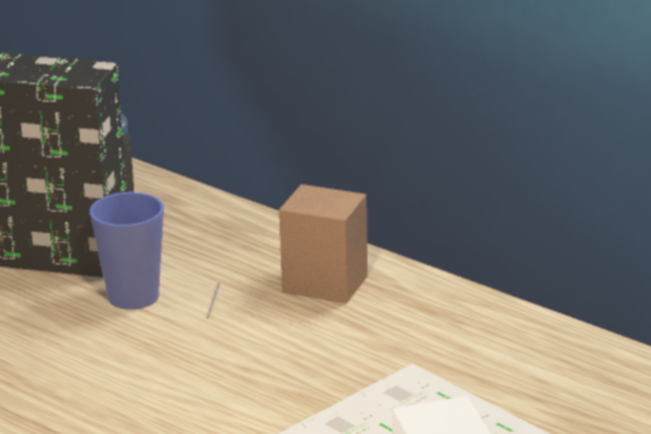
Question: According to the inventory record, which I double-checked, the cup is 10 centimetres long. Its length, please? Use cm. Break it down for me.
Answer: Actual size = 10.0 cm (as stated)
Answer: 10.0 cm
